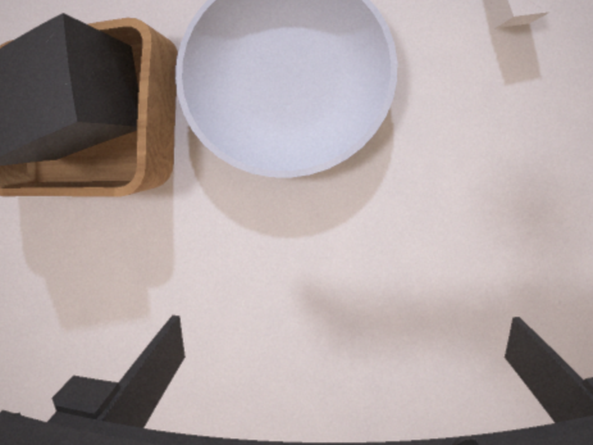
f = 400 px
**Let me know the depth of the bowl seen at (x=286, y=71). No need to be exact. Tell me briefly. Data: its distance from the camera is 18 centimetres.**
The depth is 18 centimetres.

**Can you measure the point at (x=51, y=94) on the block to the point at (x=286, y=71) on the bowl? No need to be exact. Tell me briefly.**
I get 10 centimetres.

